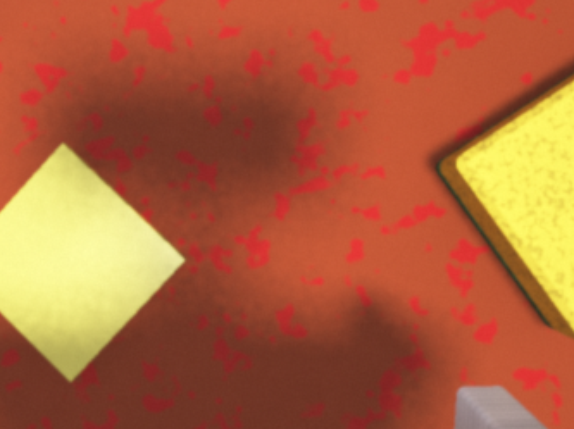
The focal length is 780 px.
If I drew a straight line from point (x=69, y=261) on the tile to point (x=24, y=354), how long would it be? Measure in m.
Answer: Roughly 0.034 meters.
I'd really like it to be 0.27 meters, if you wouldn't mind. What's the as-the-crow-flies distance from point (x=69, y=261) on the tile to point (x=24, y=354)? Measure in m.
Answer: Approximately 0.034 meters.
